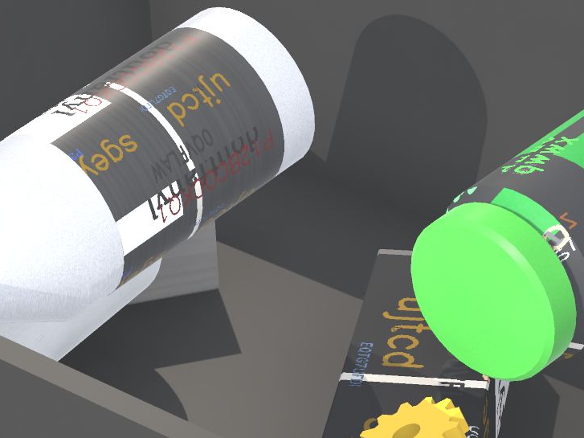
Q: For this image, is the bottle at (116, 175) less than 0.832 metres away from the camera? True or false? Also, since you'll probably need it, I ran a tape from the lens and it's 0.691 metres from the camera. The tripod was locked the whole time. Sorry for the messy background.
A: True
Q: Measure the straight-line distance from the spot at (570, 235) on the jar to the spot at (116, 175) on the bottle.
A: Straight line: 0.106 metres.
